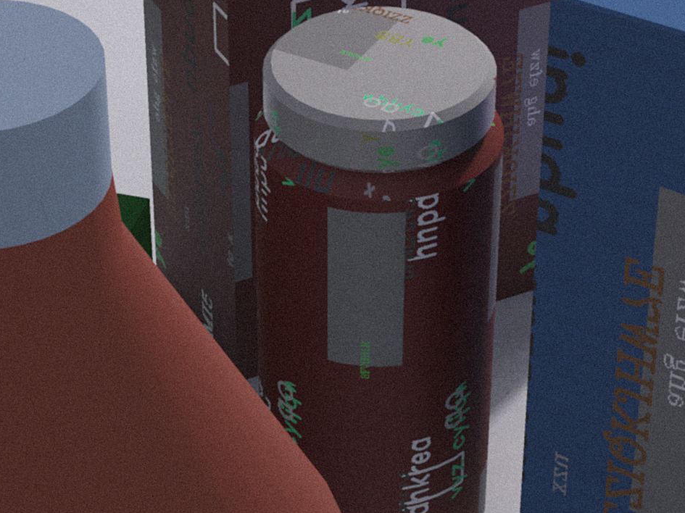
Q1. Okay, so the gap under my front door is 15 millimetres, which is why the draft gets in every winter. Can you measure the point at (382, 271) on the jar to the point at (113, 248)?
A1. 308 millimetres

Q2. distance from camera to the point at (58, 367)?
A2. 291 millimetres

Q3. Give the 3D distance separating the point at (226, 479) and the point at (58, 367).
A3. 29 millimetres

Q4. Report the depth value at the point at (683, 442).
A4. 576 millimetres

